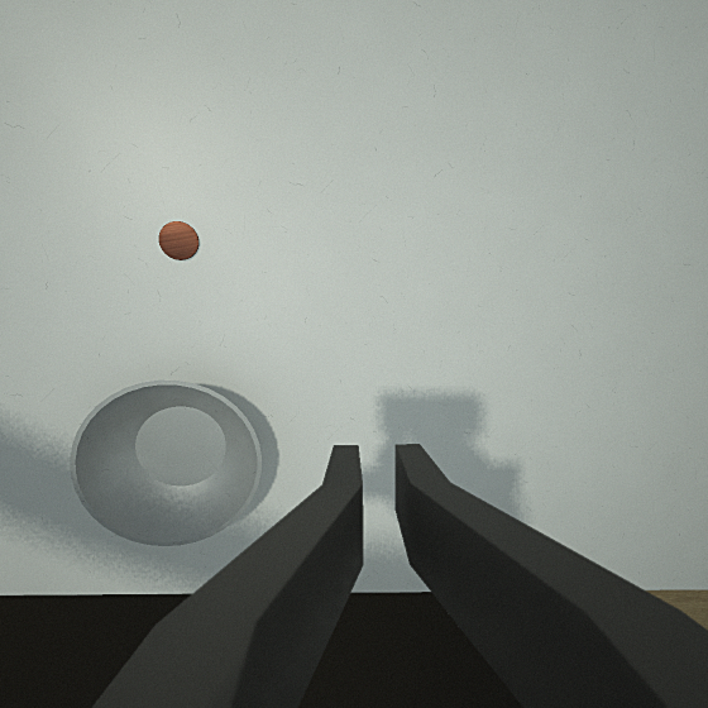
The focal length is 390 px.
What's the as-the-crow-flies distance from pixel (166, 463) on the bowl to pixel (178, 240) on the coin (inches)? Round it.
6
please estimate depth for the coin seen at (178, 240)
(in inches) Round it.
10
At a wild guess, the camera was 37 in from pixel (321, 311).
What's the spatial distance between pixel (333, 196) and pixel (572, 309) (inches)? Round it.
8
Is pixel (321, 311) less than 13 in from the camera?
yes
